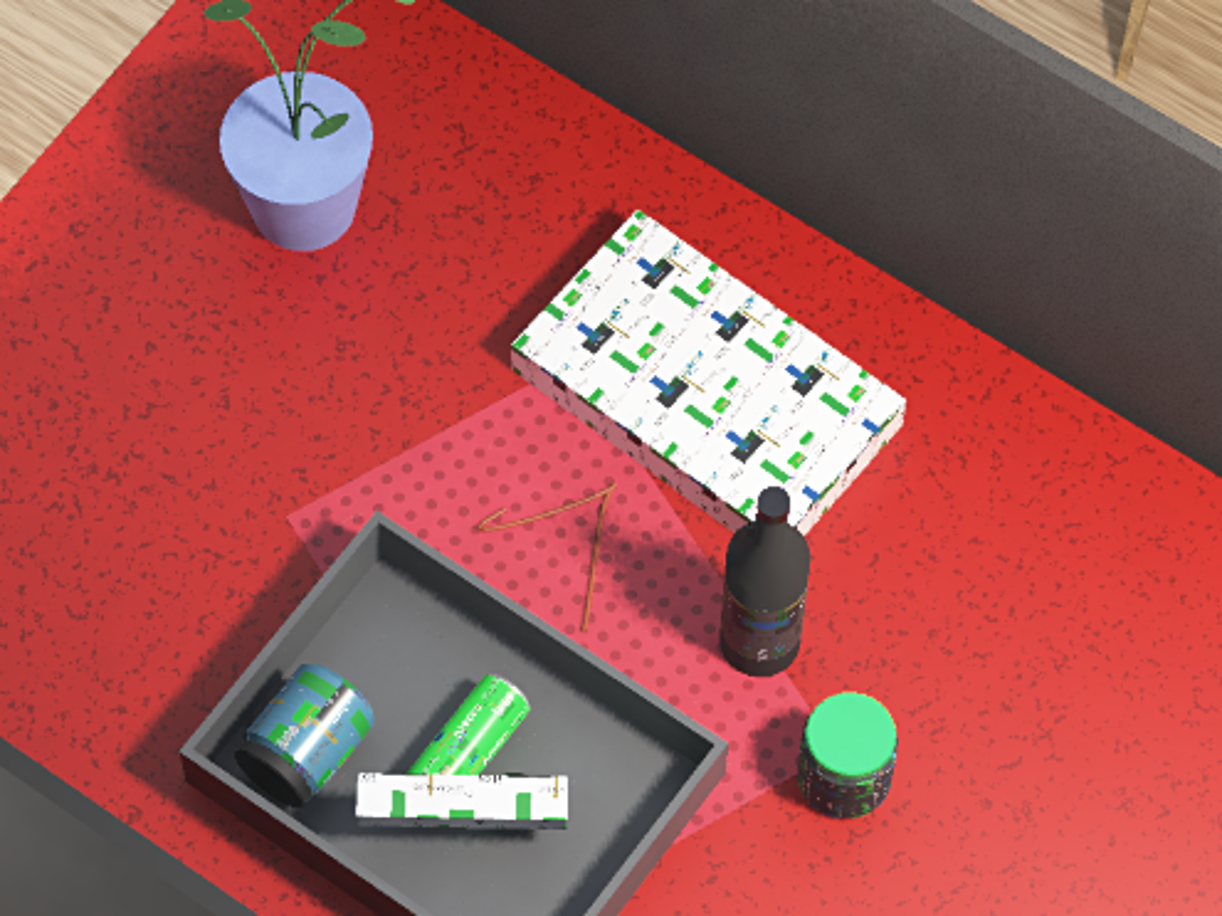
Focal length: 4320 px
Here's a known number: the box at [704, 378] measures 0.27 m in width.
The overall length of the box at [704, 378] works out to 0.45 m.
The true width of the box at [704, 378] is 0.27 m.
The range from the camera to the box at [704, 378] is 5.54 m.
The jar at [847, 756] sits 5.24 m from the camera.
